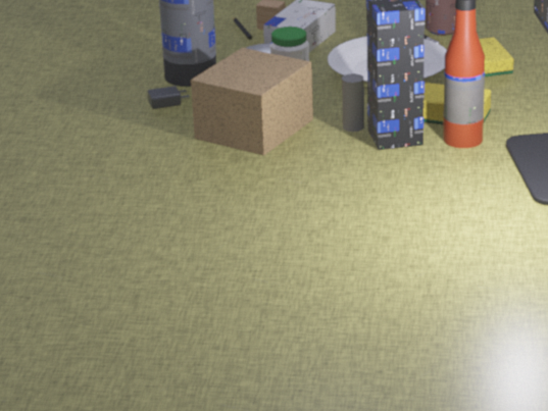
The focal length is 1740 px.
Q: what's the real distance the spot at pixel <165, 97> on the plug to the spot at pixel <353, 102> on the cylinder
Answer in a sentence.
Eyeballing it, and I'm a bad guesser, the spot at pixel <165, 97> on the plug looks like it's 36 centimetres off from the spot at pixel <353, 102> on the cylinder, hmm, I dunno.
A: The segment joining the spot at pixel <165, 97> on the plug and the spot at pixel <353, 102> on the cylinder has a length of 32 centimetres.
